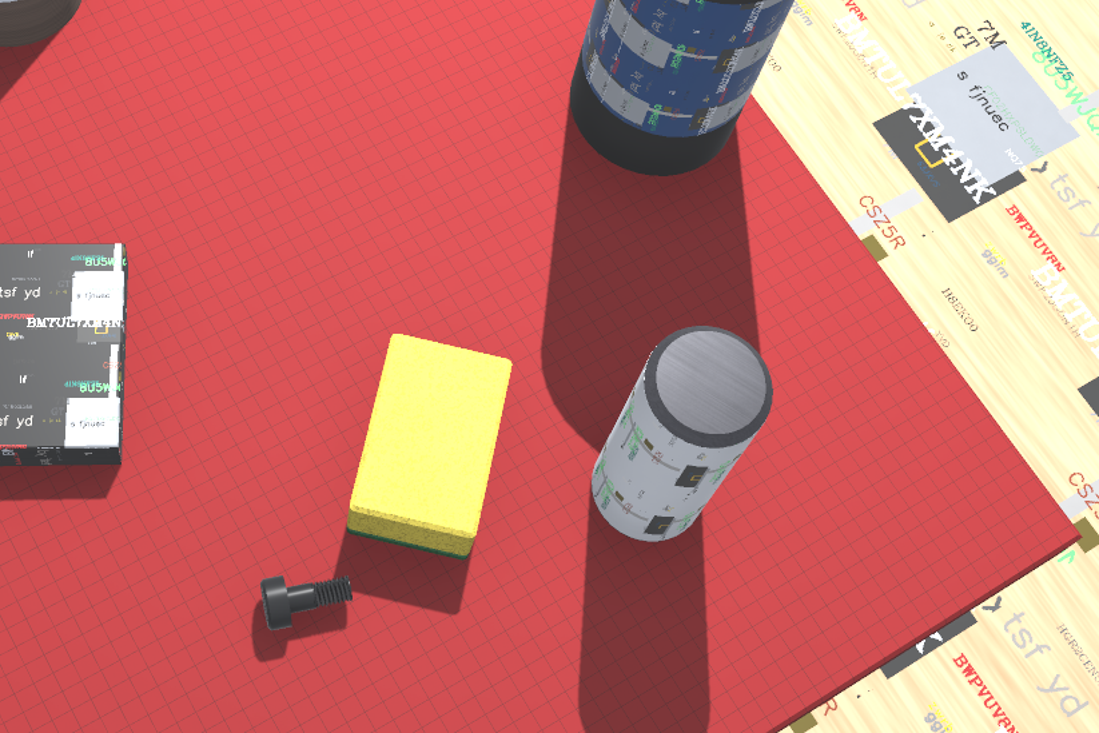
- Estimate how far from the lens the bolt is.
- 776 mm
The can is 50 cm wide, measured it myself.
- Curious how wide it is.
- It looks closer to 50 mm, so I'd double-check that 50 cm.
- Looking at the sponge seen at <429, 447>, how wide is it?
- 56 mm
